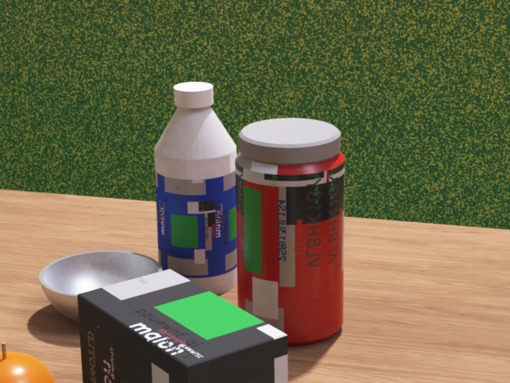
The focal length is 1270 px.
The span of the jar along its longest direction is 161 mm.
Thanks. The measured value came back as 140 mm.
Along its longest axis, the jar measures 140 mm.
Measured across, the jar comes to 65 mm.
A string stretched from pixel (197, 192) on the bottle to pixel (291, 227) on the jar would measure 105 mm.
